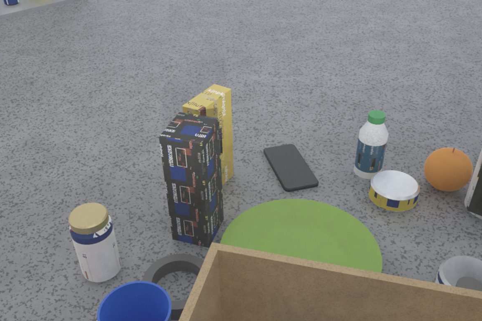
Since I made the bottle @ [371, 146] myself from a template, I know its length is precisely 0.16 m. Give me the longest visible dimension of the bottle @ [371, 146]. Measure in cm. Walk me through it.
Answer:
Actual size = 16.0 cm (your figure)
No estimate is needed, so the answer is 16.0 cm.
